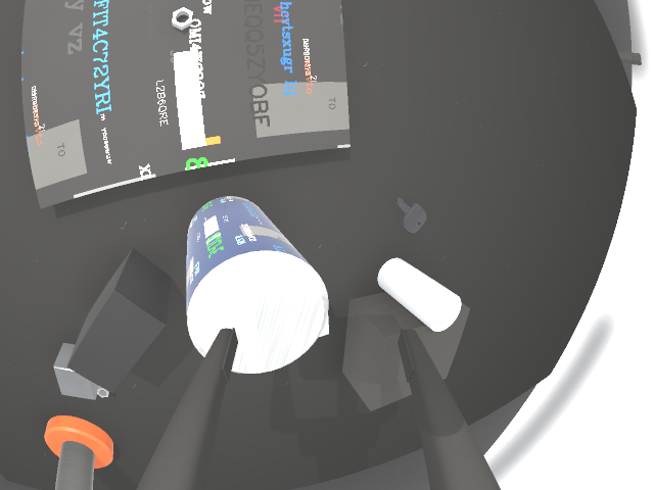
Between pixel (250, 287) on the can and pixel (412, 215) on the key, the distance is 0.22 m.
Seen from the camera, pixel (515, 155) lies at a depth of 0.34 m.
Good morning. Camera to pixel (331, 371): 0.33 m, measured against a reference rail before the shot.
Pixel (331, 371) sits 0.33 m from the camera.
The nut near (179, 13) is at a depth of 0.14 m.
